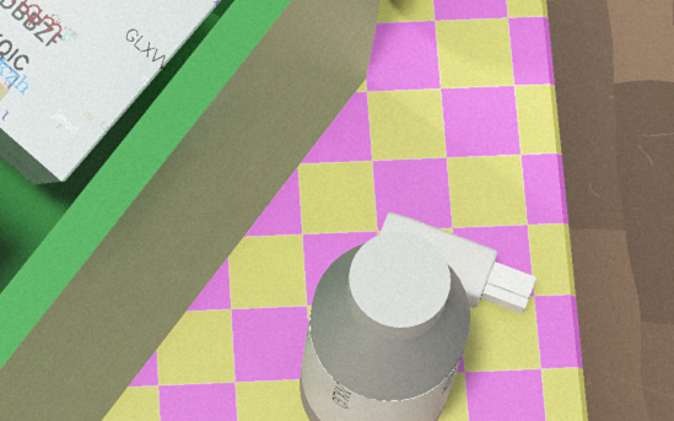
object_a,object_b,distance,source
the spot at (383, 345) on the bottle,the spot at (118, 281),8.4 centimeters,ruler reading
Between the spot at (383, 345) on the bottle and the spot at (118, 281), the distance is 8.4 centimeters.
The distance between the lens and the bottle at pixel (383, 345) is 87.1 centimeters.
